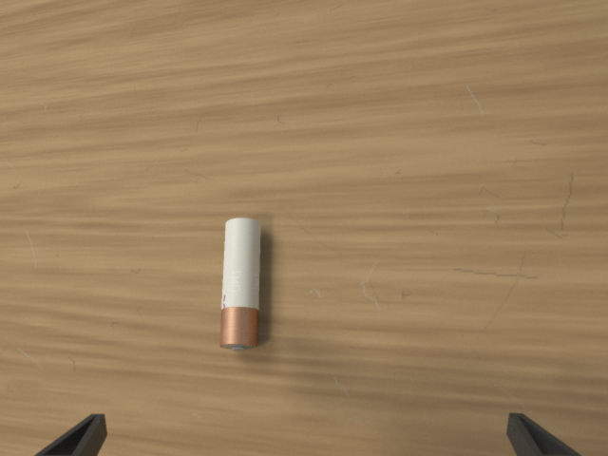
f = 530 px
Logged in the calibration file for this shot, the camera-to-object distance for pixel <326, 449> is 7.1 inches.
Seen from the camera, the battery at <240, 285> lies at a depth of 7.7 inches.
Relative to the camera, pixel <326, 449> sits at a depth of 7.1 inches.
